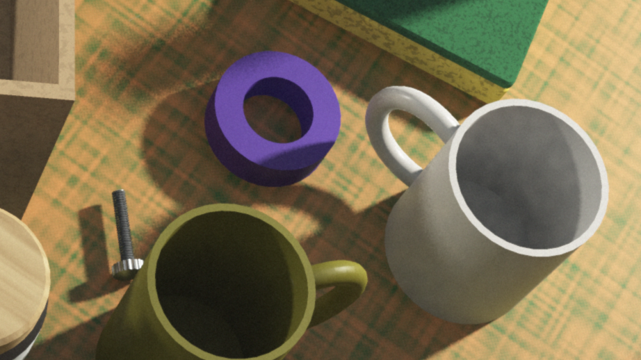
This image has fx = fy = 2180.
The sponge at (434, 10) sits 98.7 cm from the camera.
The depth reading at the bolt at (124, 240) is 91.5 cm.
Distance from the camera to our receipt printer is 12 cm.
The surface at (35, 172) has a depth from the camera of 87 cm.
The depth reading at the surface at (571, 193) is 93.4 cm.
